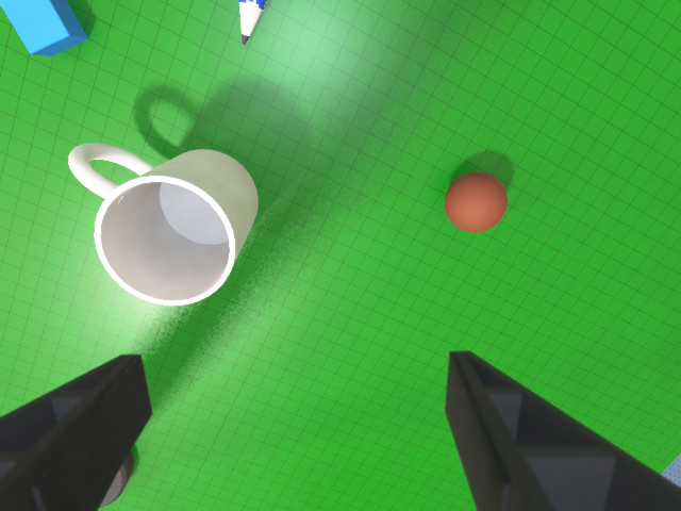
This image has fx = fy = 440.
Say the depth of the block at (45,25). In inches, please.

10.3 in from the camera.

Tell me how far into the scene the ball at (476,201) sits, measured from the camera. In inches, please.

Somewhere near 11.6 in.

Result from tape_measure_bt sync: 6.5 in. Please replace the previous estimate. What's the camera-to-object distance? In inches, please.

6.5 in from the camera.

